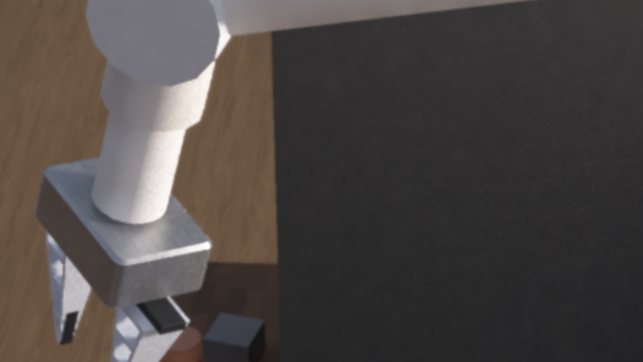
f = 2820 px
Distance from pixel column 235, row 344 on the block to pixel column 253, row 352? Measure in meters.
0.02

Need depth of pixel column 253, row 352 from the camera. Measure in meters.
2.14

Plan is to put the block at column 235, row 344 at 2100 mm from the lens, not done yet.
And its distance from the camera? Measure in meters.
2.13

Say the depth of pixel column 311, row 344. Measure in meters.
1.84

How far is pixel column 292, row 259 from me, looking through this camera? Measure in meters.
1.81

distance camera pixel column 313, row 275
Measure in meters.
1.81

